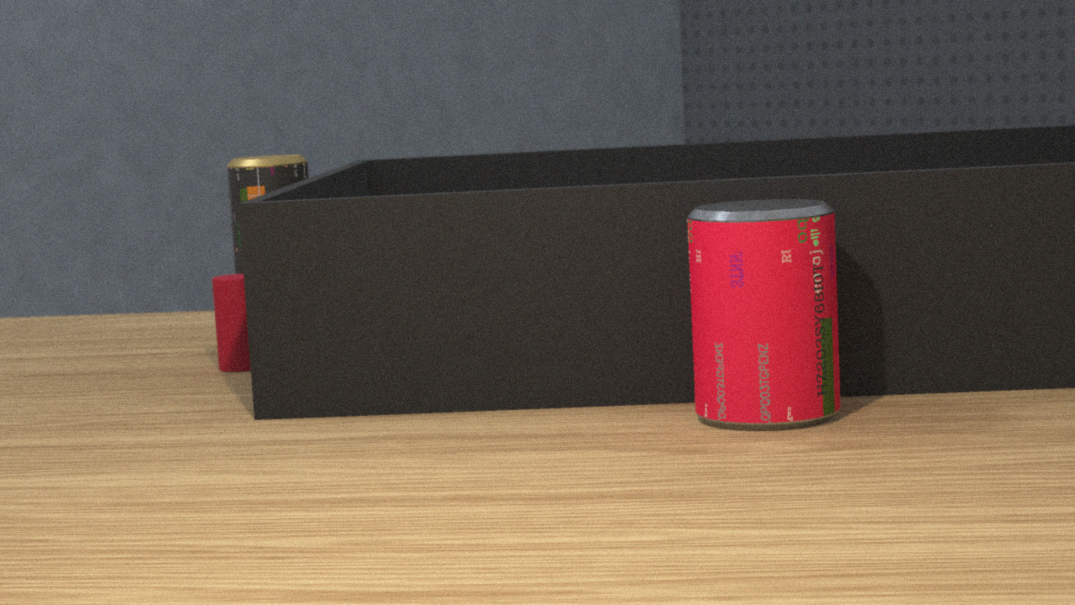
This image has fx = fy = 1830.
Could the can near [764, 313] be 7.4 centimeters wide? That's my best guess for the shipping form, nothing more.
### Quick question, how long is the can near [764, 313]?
11.5 centimeters

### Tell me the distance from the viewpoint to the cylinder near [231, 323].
117 centimeters

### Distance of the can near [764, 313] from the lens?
89.8 centimeters

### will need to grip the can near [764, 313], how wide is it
7.2 centimeters

